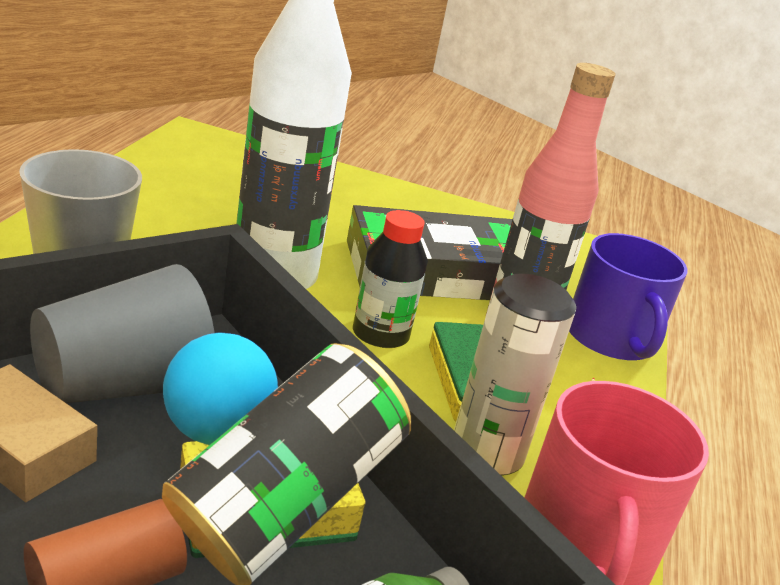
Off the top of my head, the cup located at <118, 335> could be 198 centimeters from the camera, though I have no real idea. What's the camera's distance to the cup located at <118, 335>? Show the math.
Actual size ~ 11.5 cm
Endpoints: (37, 370), (209, 315)
Size in the image = sqrt((209 - 37)**2 + (370 - 315)**2) = 181 px
Focal length ~ 910 px
Depth = focal length * actual size / size in the image = 910 * 11.5 / 181 = 57.8 cm
